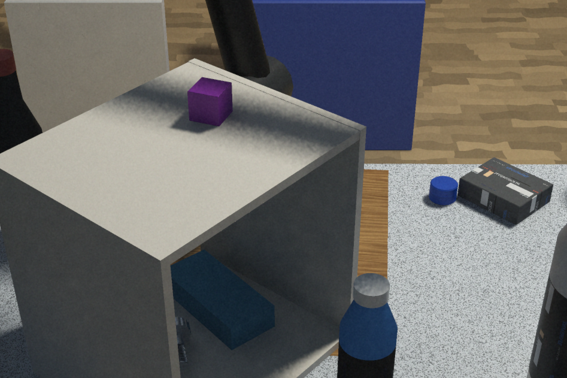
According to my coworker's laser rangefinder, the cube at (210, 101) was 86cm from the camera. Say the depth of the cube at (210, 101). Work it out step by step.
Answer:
Depth = 86.0 cm (given)
No estimate is needed, so the answer is 86.0 cm.
